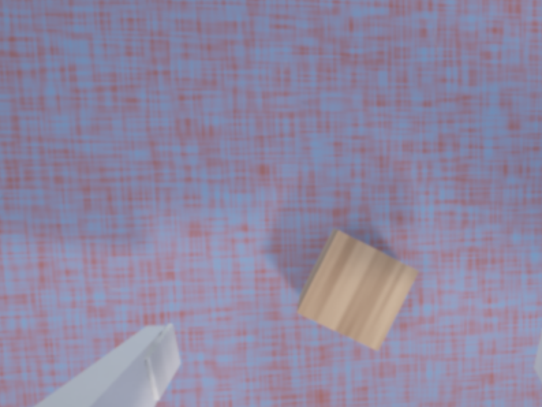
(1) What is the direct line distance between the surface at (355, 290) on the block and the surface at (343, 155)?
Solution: Measured point to point, the surface at (355, 290) on the block and the surface at (343, 155) are 61 millimeters apart.
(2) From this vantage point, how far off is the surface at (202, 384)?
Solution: The range from the camera to the surface at (202, 384) is 184 millimeters.
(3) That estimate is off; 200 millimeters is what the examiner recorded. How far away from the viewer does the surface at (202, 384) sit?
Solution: The depth of the surface at (202, 384) is 200 millimeters.
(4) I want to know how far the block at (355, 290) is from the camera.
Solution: In camera coordinates, the block at (355, 290) has a depth of 160 millimeters.
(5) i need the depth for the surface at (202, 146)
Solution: Measured from the camera, the surface at (202, 146) is 203 millimeters away.
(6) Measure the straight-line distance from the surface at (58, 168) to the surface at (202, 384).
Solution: Going straight from the surface at (58, 168) to the surface at (202, 384) covers 113 millimeters.
